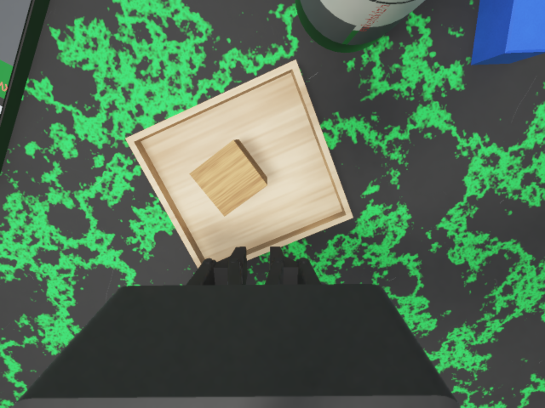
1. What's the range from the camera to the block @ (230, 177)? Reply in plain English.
Along the camera's viewing axis, the block @ (230, 177) is 5.9 inches out.
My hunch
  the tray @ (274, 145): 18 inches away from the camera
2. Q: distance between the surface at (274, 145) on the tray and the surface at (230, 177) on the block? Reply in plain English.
Measured in 3D, the distance from the surface at (274, 145) on the tray to the surface at (230, 177) on the block is 1.8 inches.
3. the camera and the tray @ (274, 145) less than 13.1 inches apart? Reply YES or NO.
YES
